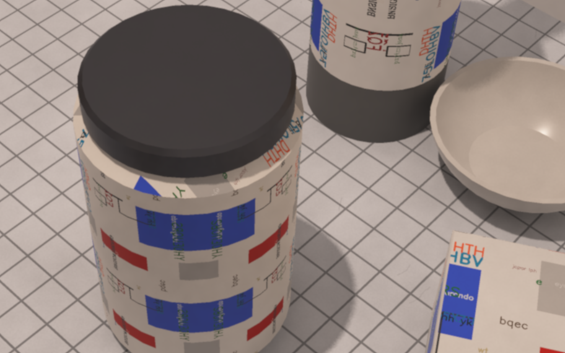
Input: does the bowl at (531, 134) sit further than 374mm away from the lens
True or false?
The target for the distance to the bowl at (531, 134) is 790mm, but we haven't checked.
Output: true
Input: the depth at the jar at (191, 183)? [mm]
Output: 377mm
